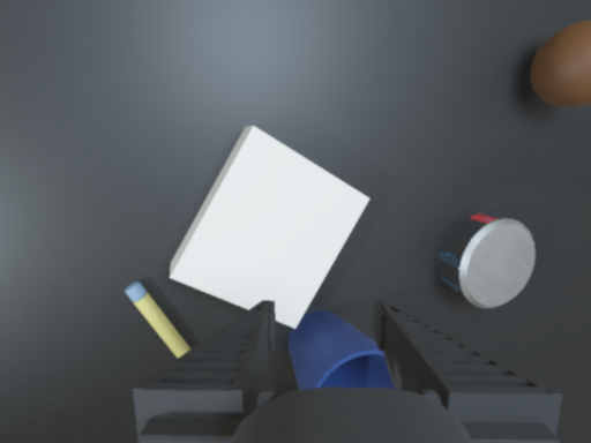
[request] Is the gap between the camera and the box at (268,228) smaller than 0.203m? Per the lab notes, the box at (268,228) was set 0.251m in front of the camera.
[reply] No
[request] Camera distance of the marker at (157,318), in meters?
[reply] 0.262
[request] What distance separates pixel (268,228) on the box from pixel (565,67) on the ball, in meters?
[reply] 0.263
